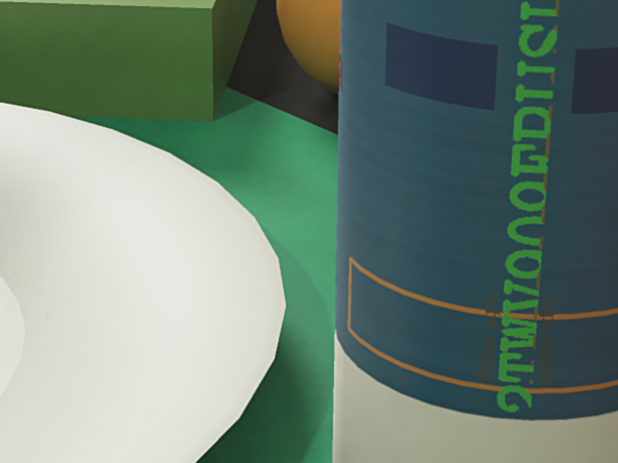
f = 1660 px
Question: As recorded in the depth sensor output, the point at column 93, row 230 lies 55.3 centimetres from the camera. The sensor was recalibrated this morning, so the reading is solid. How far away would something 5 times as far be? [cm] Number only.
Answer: 276.5

